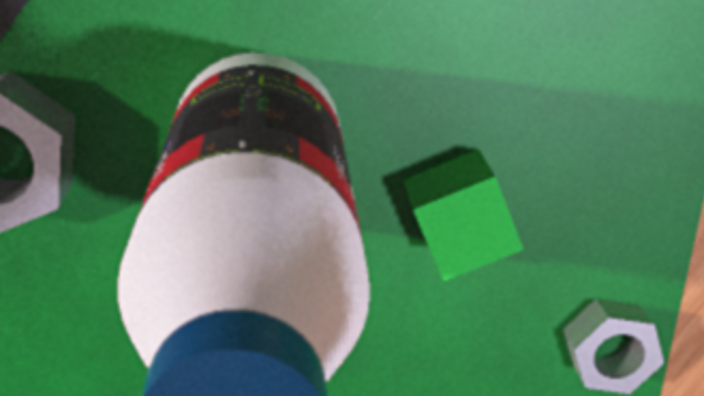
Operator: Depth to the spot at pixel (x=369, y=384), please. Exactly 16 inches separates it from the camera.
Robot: 16 inches from the camera.
